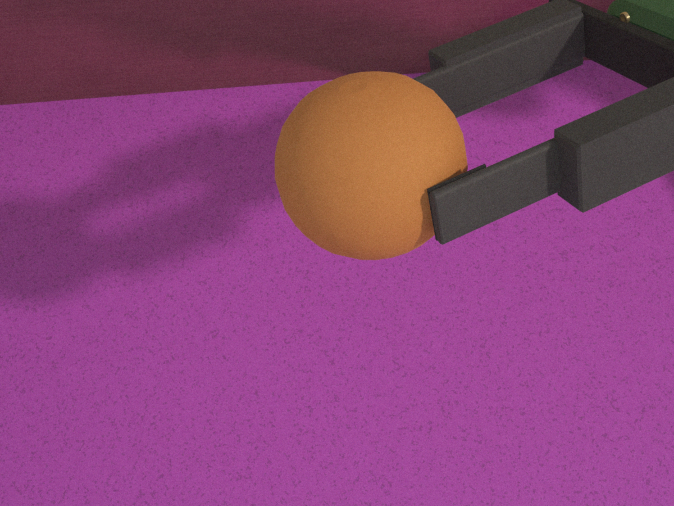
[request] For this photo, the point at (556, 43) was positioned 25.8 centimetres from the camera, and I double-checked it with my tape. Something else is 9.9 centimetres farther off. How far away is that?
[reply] 35.7 centimetres
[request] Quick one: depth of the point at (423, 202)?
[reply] 20.2 centimetres
